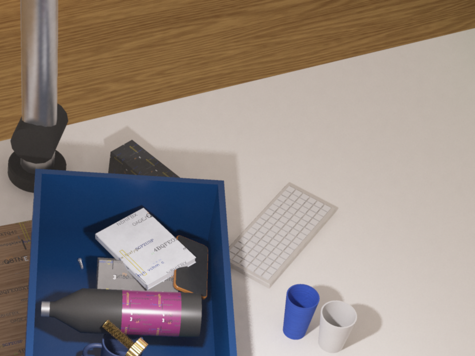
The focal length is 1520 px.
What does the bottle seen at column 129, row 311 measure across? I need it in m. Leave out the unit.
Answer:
0.08
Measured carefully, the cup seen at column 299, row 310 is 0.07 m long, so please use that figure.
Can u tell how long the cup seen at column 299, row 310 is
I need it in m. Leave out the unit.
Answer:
0.07
